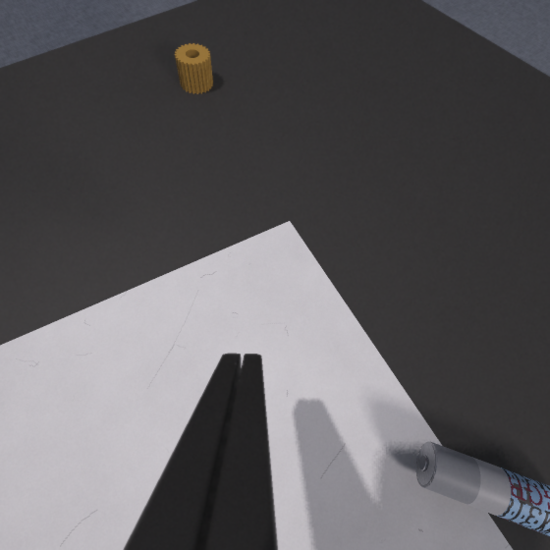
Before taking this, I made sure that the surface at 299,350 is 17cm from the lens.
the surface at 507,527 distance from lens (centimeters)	14.3
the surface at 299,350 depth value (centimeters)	17
